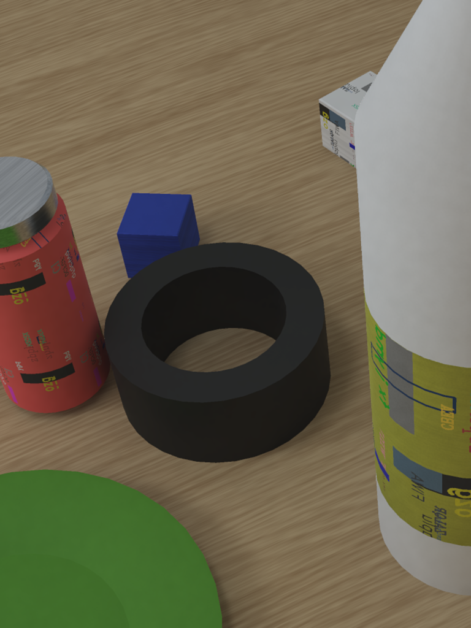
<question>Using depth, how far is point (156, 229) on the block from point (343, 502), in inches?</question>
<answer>around 8 inches</answer>
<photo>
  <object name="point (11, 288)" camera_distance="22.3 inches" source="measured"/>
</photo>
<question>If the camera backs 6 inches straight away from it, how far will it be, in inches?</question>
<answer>28.3 inches</answer>
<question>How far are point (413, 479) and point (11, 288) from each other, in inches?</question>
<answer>around 8.4 inches</answer>
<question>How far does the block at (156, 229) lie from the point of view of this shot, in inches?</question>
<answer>around 26.8 inches</answer>
